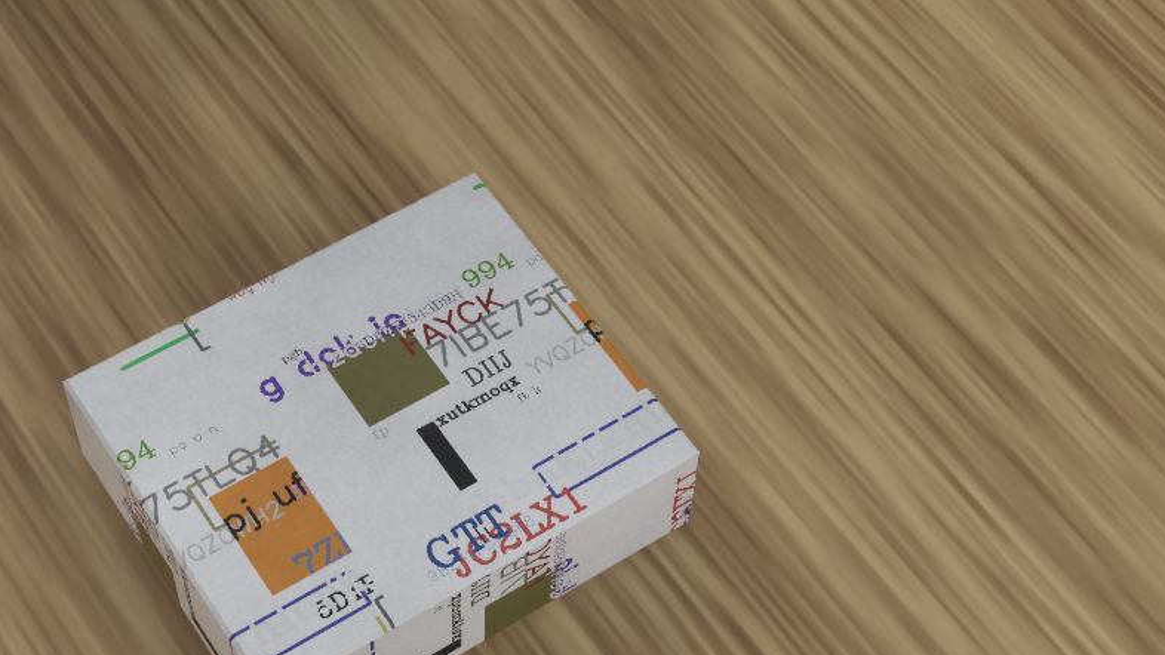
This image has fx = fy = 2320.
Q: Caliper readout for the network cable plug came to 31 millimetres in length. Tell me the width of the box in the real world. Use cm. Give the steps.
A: Depth ≈ 40.9 cm
Edge pixels: (162, 576), (594, 323)
Size in the image = √((594 - 162)² + (576 - 323)²) = 501 px
Actual size = depth · size in the image / focal length = 40.9 · 501 / 2320 = 8.8 cm
